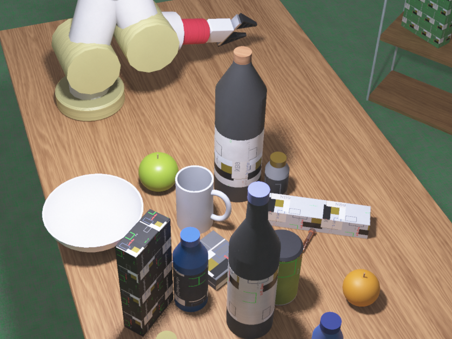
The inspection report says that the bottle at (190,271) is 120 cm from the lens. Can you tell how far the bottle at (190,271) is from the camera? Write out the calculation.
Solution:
Depth ≈ 120.0 cm (from the question)
So the depth is 120.0 cm.
